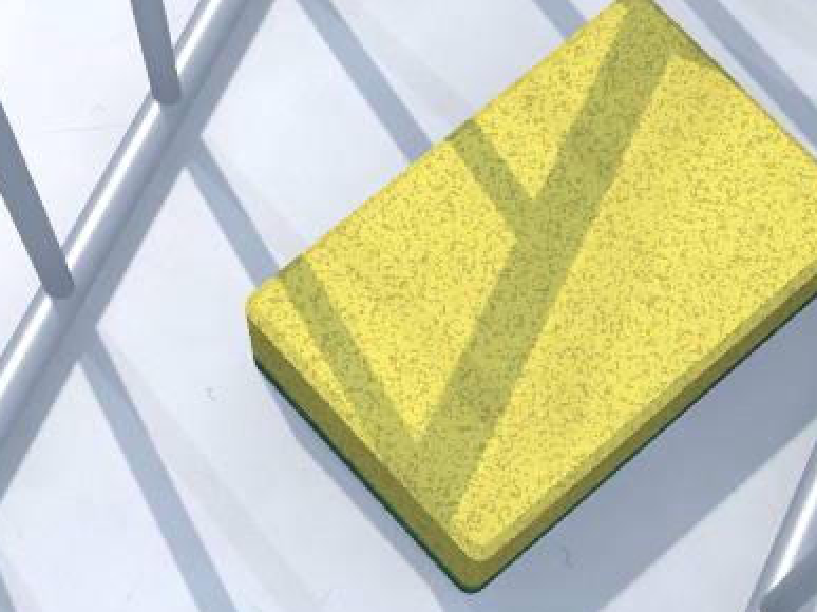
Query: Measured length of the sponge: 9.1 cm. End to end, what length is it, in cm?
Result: 9.1 cm.
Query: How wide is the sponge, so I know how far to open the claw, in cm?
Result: ~6 cm.
